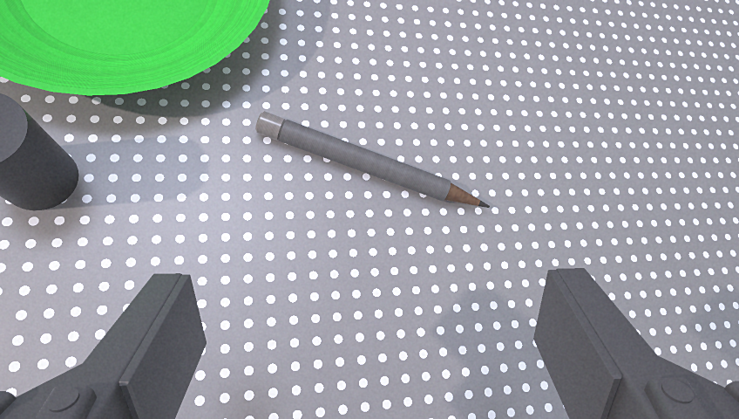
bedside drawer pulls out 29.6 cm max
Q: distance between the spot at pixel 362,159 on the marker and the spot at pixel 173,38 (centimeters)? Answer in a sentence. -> Measured in 3D, the distance from the spot at pixel 362,159 on the marker to the spot at pixel 173,38 is 11.1 cm.
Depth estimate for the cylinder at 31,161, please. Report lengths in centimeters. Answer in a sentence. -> Seen from the camera, the cylinder at 31,161 lies at a depth of 16.4 cm.
